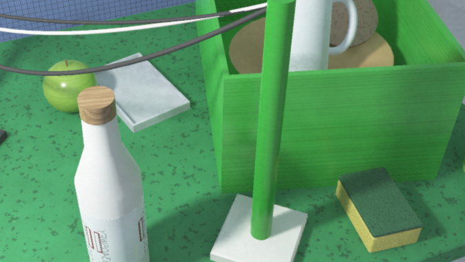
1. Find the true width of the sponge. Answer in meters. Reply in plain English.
For the sponge, the width is 0.064 meters.
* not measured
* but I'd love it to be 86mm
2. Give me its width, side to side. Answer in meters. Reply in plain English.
The width across the sponge works out to 0.064 meters.
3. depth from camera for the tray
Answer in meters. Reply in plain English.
Measured from the camera, the tray is 0.852 meters away.
